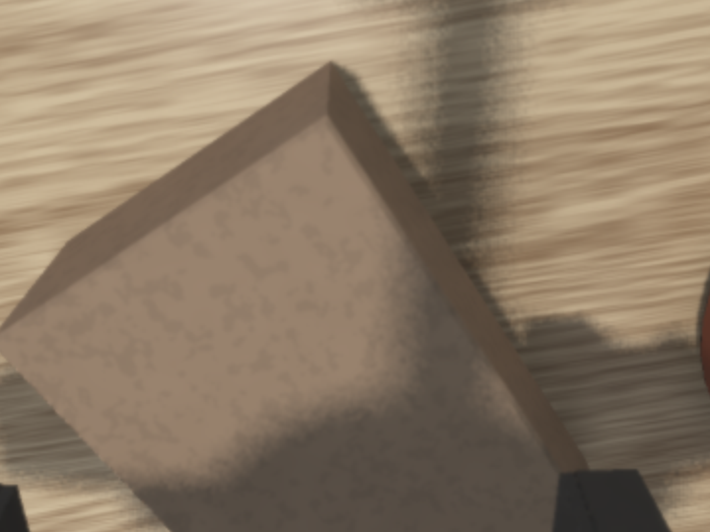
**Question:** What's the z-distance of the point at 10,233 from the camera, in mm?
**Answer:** 178 mm

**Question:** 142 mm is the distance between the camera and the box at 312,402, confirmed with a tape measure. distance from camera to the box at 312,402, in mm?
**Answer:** 142 mm

